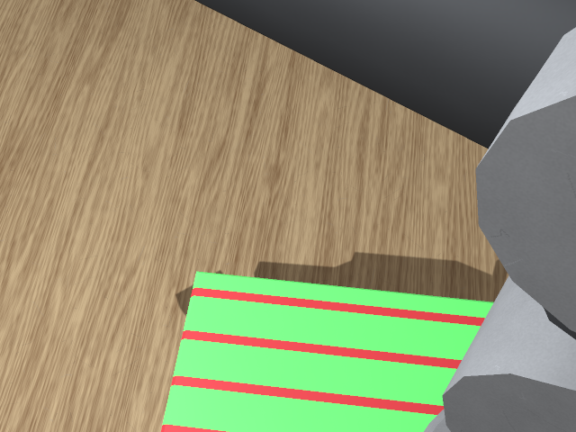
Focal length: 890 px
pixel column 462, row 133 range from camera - 22.7 cm
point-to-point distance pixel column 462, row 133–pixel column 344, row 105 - 129 cm
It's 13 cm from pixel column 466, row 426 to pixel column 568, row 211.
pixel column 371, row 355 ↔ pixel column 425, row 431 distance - 7.5 cm
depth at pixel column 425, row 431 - 46.7 cm
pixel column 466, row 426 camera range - 31.2 cm
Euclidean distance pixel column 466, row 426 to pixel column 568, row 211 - 13 cm
